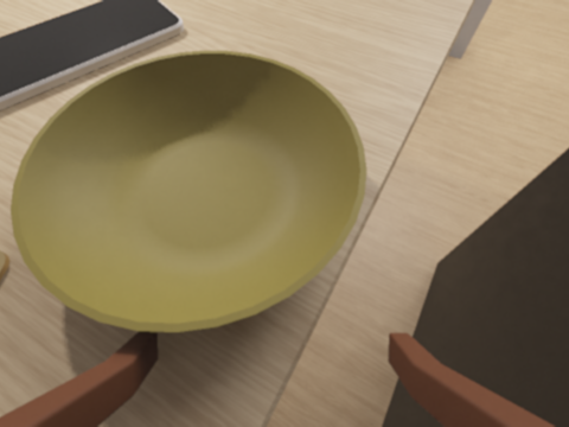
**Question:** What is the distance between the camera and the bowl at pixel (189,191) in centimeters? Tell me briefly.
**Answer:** The depth of the bowl at pixel (189,191) is 17.9cm.

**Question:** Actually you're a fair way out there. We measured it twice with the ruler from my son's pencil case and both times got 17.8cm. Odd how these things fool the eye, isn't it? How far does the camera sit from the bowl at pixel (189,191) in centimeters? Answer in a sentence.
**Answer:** Relative to the camera, the bowl at pixel (189,191) sits at a depth of 17.8cm.

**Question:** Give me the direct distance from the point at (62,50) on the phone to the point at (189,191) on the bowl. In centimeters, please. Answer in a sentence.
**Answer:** The vector from the point at (62,50) on the phone to the point at (189,191) on the bowl has a length of 16.4cm.

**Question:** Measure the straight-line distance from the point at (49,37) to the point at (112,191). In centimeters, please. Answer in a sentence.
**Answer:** As the crow flies, the point at (49,37) to the point at (112,191) is 16.4cm.

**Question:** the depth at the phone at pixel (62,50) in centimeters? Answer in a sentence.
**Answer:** The phone at pixel (62,50) has a depth from the camera of 23.4cm.

